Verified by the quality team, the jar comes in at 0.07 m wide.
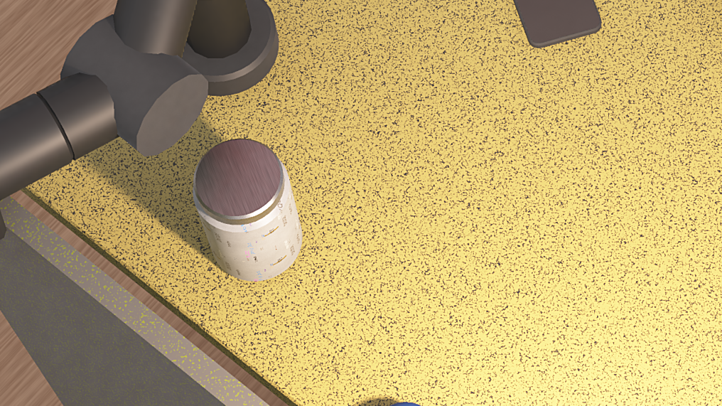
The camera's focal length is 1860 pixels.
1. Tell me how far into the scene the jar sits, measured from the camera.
1.36 m
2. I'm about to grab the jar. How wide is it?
0.07 m
